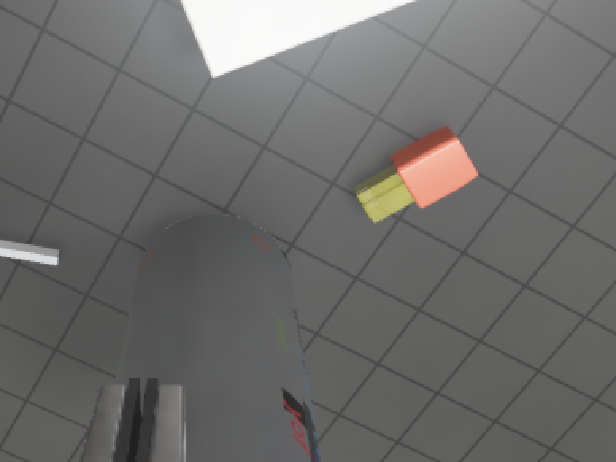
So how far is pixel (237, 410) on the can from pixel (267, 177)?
0.104 m

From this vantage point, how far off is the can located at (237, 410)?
0.175 m

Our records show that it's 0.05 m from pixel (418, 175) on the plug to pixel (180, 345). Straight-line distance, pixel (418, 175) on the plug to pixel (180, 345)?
0.05 m

